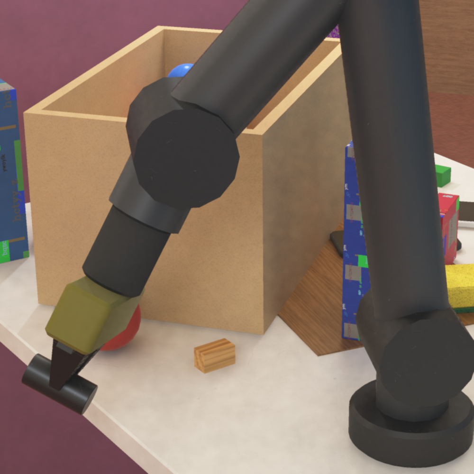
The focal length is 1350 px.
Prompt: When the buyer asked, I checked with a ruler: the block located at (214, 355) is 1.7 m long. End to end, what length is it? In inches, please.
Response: I think there's been a mix-up: it looks like 1.7 inches, not 1.7 m.

